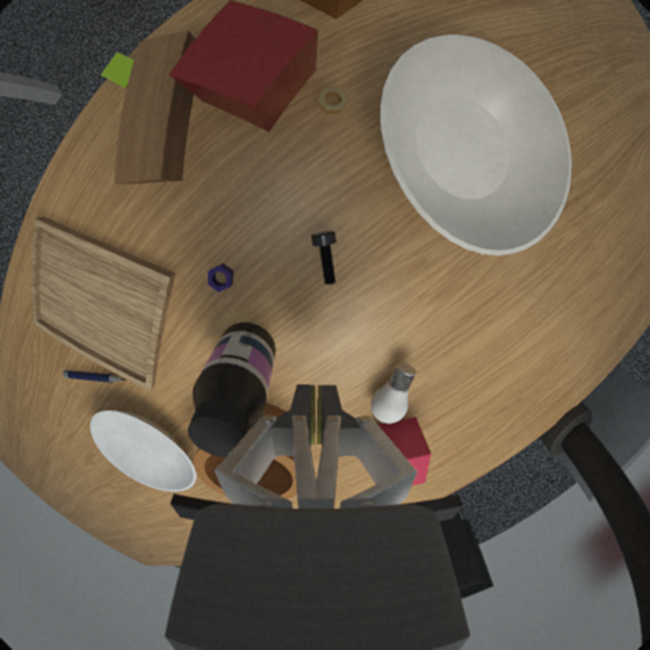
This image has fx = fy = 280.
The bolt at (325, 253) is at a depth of 16.8 cm.
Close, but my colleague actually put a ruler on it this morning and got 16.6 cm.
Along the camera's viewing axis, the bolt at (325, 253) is 16.6 cm out.
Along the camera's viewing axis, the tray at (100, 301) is 17.6 cm out.
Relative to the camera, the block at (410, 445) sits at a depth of 21.3 cm.
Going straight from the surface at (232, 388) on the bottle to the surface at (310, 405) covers 4 cm.
